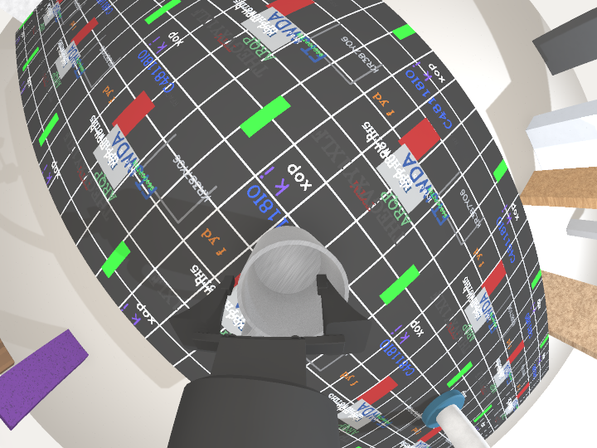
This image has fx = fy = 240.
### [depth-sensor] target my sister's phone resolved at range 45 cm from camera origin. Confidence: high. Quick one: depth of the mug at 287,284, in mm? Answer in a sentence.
Relative to the camera, the mug at 287,284 sits at a depth of 260 millimeters.

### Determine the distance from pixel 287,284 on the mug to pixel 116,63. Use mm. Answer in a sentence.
In the real scene, pixel 287,284 on the mug and pixel 116,63 are separated by 383 millimeters, point to point.

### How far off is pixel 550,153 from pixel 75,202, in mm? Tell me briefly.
Pixel 75,202 and pixel 550,153 are 2407 millimeters apart.

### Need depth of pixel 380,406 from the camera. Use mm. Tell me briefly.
The distance between the lens and pixel 380,406 is 295 millimeters.

